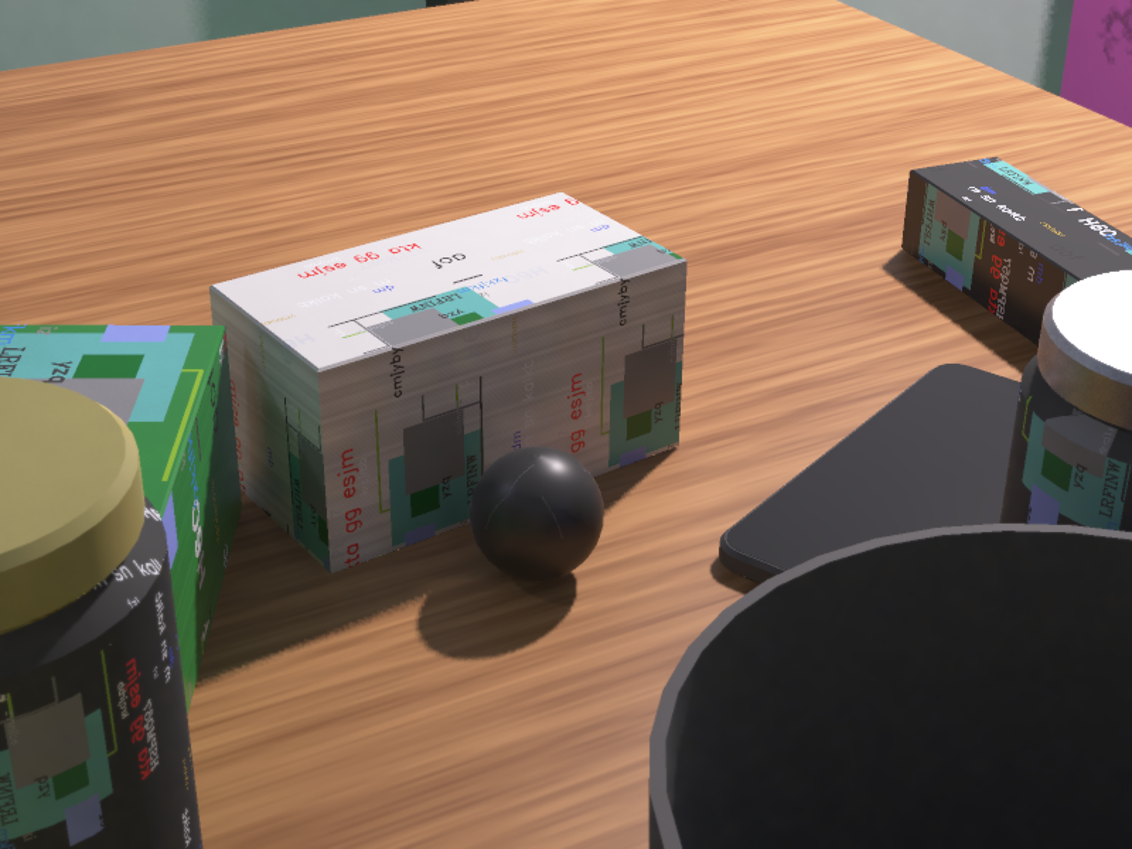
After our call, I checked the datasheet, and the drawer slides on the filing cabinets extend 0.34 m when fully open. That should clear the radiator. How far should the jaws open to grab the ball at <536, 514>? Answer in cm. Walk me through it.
Depth ≈ 53.2 cm
Edges: (489, 561), (584, 466)
Span in pixels = √((584 - 489)² + (561 - 466)²) = 134 px
Focal length ≈ 1830 px
Physical span = depth × span in pixels / focal length = 53.2 × 134 / 1830 = 3.9 cm
